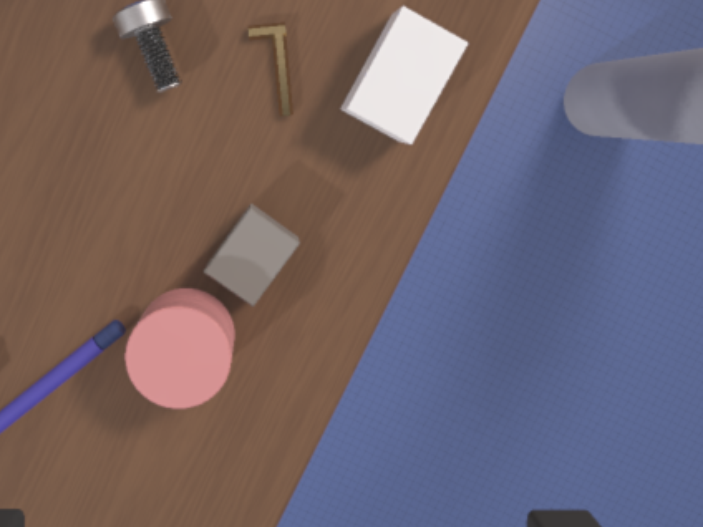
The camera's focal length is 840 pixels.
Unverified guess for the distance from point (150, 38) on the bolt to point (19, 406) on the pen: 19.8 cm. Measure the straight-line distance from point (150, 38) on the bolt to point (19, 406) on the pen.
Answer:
About 17.2 cm apart.
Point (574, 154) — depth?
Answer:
Its depth is about 107.1 cm.
